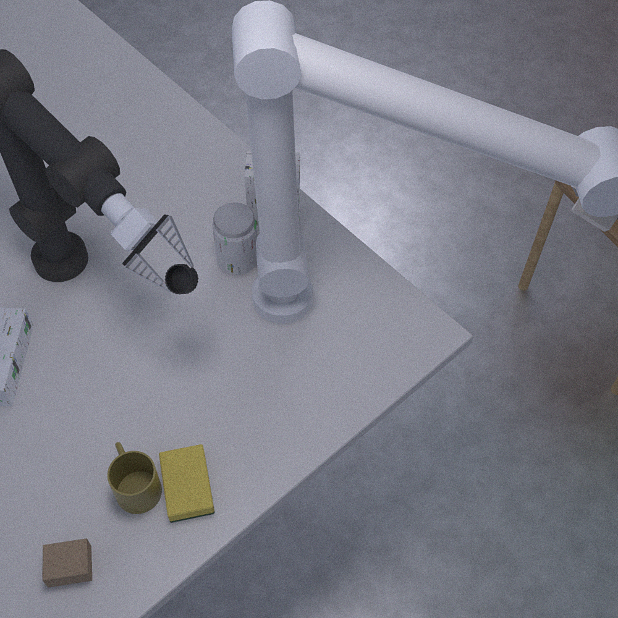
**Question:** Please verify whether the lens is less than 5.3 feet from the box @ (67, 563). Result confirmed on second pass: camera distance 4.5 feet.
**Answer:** yes

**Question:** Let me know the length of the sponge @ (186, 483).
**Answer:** It's 0.4 feet long.

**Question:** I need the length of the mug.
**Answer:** It's 0.4 feet long.

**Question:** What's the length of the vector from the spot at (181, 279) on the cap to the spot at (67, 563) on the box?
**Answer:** 1.5 feet

